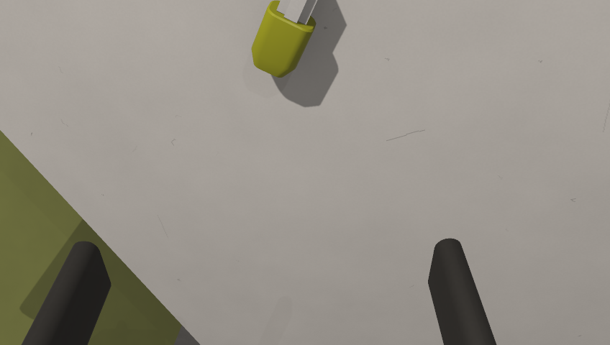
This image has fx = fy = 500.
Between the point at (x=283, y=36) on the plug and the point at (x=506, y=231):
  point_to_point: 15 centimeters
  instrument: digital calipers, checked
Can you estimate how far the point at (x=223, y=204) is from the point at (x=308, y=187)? 5 centimeters
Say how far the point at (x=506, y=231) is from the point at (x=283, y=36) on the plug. 15 centimeters
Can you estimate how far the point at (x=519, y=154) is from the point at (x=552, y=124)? 2 centimeters
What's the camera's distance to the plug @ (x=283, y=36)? 19 centimeters
